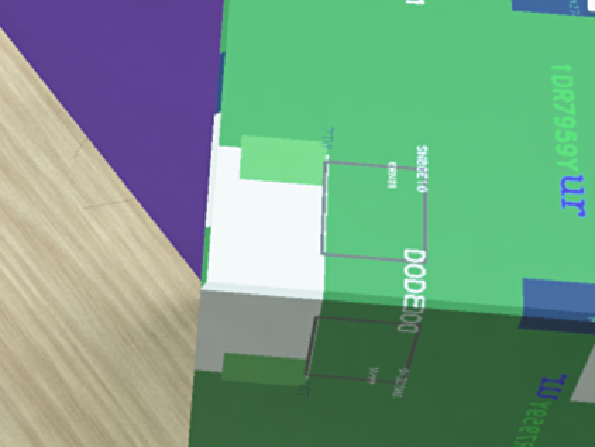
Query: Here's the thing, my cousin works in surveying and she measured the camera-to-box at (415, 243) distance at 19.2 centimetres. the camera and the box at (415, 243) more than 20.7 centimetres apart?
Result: No.
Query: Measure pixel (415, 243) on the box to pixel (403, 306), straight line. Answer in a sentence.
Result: It comes to 0.8 centimetres.
